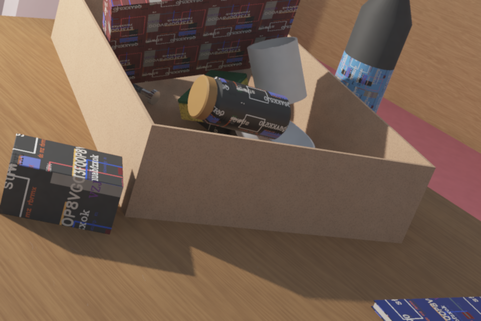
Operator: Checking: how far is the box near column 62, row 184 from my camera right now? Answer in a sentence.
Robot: In camera coordinates, the box near column 62, row 184 has a depth of 87 centimeters.
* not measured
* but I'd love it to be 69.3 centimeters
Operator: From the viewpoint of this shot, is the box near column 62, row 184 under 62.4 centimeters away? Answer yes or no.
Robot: no
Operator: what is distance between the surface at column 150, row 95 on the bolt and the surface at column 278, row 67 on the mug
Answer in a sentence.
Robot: The direct distance between the surface at column 150, row 95 on the bolt and the surface at column 278, row 67 on the mug works out to 22.8 centimeters.
